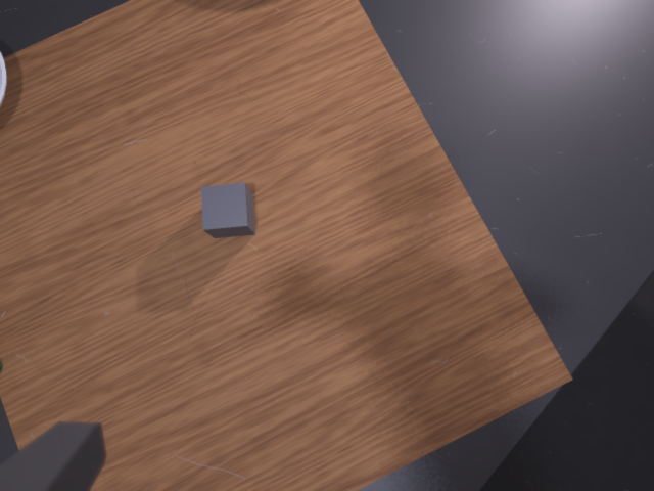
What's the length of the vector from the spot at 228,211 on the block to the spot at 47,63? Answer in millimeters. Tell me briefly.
Looks like 213 mm.

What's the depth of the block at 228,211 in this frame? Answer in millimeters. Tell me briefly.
355 mm from the camera.

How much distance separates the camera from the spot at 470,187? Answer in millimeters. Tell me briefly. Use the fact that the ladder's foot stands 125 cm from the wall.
It's roughly 384 mm from the lens.

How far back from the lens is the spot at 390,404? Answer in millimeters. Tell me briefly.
The depth is 358 mm.

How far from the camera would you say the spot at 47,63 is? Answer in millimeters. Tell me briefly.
Roughly 416 mm from the viewpoint.

